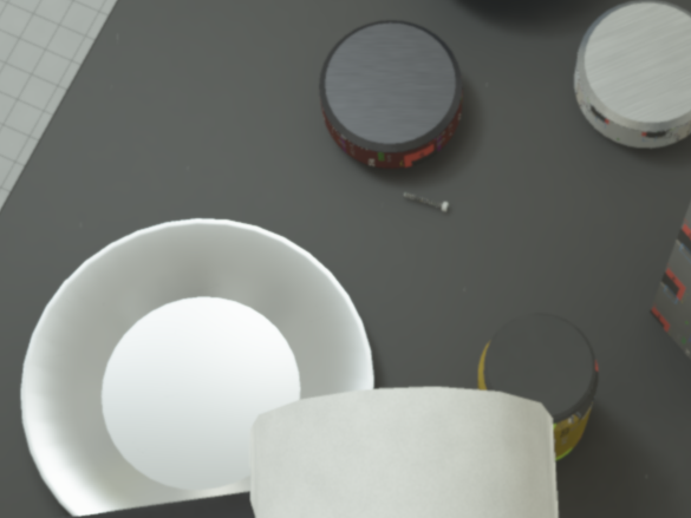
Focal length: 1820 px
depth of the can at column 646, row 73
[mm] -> 1074 mm
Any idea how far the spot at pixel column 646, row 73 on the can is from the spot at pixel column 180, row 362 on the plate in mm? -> 323 mm
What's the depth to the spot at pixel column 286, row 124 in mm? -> 1114 mm
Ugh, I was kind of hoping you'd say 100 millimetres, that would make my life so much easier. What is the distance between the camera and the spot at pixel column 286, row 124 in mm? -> 1114 mm
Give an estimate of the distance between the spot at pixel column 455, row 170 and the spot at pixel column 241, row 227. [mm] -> 134 mm
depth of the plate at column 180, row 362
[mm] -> 1067 mm
